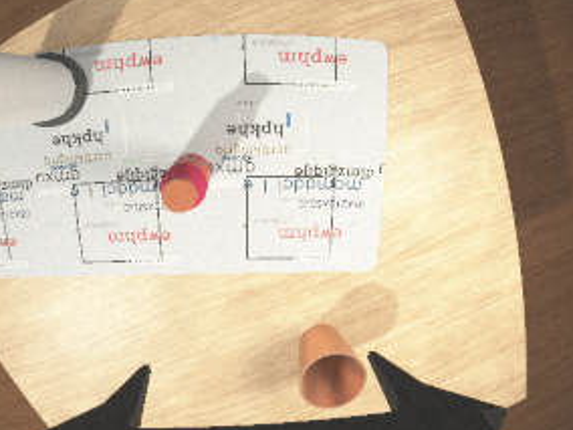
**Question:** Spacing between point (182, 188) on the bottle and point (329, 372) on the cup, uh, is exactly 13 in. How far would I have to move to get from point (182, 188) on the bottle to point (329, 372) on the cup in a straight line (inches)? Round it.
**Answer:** 13 in

